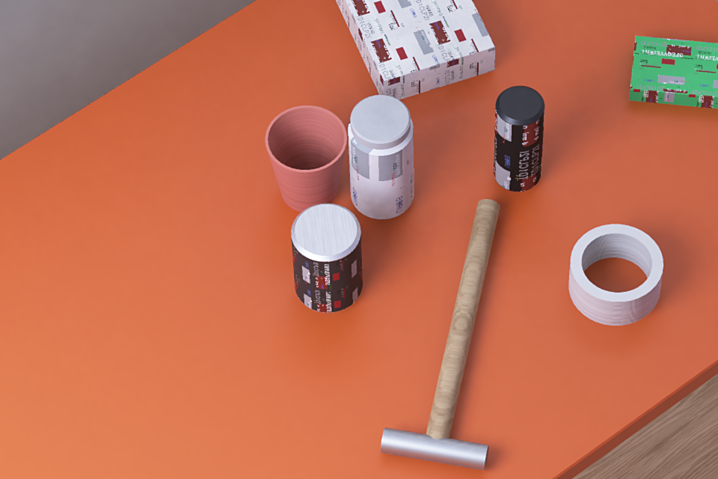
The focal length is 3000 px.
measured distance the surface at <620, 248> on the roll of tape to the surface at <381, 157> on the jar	28 centimetres
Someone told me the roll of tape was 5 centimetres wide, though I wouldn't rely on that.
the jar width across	7 centimetres
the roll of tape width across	10 centimetres
